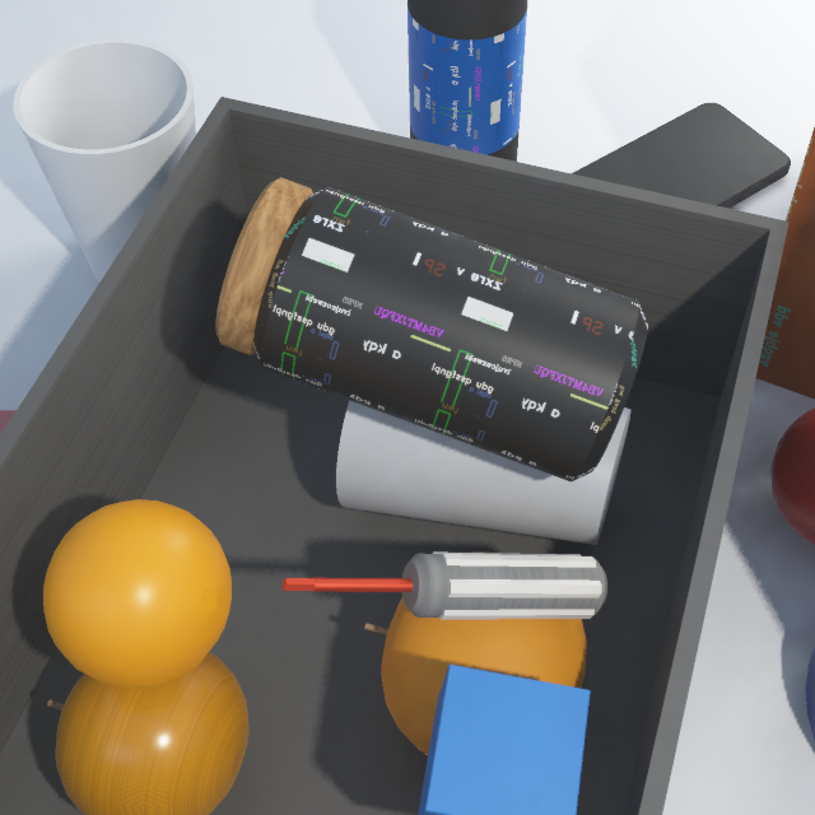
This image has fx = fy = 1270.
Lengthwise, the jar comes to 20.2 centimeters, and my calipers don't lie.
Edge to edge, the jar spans 9.6 centimeters.
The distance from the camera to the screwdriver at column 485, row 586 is 58.5 centimeters.
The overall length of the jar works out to 20.2 centimeters.
